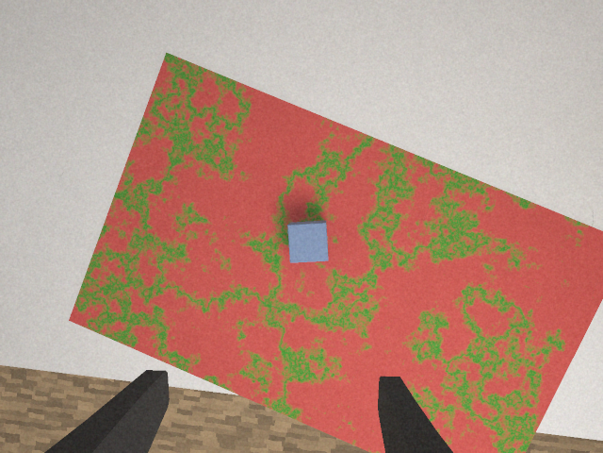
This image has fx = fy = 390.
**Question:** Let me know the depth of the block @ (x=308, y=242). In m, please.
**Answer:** 0.379 metres

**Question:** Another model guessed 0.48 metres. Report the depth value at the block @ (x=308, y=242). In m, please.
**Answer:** 0.379 metres

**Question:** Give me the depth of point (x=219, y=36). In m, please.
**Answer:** 0.407 metres

